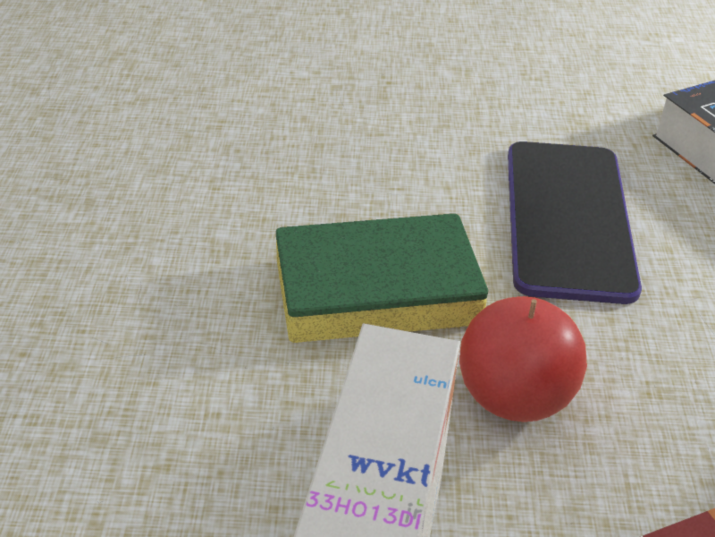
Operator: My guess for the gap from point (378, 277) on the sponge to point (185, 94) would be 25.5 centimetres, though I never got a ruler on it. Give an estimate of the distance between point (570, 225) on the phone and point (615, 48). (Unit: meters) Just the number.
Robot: 0.249
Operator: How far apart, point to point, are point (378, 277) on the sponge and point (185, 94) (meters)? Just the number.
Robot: 0.262
